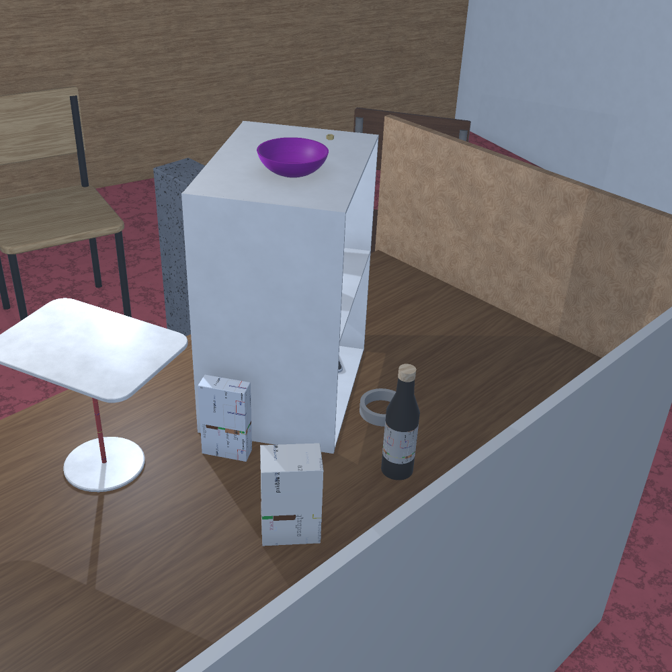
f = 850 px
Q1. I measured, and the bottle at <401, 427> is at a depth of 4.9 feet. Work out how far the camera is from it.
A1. 4.9 feet.

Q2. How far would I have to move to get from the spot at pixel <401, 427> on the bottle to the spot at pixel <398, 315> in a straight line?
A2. 1.9 feet.

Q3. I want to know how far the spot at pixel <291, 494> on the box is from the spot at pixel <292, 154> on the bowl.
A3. 1.9 feet.

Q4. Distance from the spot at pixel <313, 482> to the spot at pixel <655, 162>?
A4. 11.4 feet.

